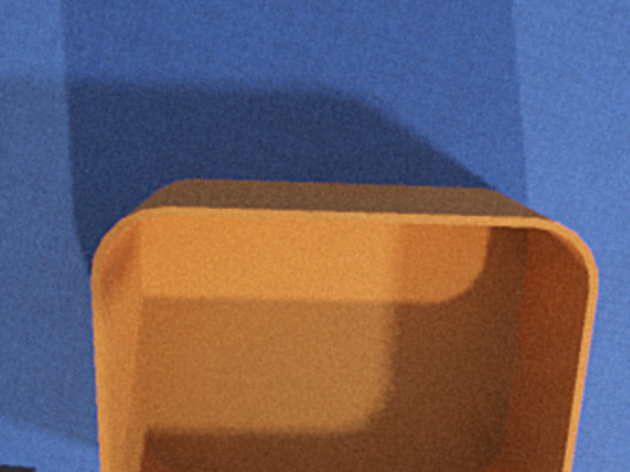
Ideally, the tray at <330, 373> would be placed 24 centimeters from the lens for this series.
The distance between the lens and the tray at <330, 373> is 20 centimeters.
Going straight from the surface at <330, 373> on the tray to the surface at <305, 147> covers 7 centimeters.
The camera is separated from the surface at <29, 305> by 19 centimeters.
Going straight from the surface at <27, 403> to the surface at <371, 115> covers 13 centimeters.
